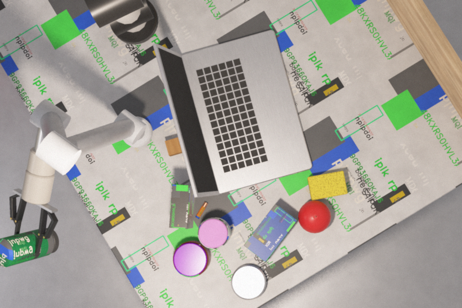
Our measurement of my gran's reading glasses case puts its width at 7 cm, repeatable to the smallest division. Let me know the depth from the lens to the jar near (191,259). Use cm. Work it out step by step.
Real size ≈ 8.4 cm
Edges: (177, 247), (205, 270)
Size in the image = √((205 - 177)² + (270 - 247)²) = 36 px
Focal length ≈ 960 px
Distance from the camera = focal length × real size / size in the image = 960 × 8.4 / 36 = 224.0 cm
